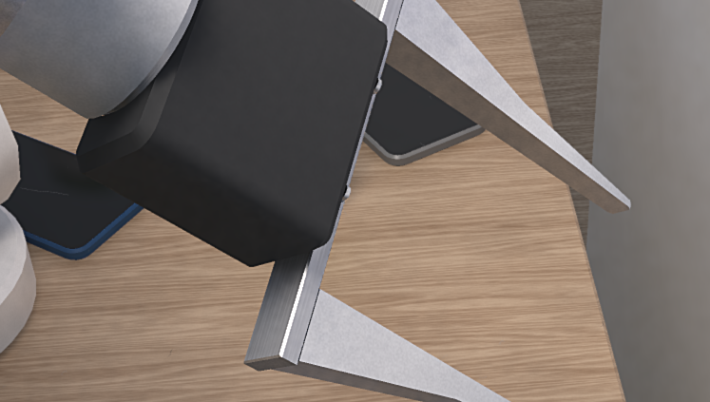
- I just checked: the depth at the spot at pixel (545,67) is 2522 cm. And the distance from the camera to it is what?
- Roughly 2522 millimetres. The 2522 cm figure must have the wrong number or unit.
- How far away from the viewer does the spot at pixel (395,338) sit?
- Approx. 370 millimetres.
